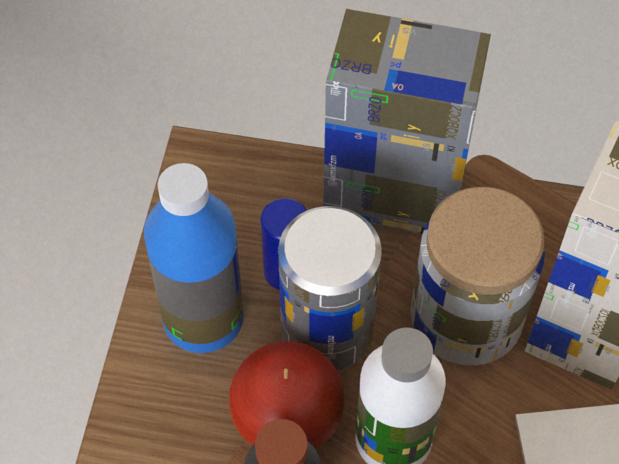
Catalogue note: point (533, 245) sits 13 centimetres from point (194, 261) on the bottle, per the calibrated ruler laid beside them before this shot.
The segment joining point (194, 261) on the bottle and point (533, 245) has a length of 13 centimetres.
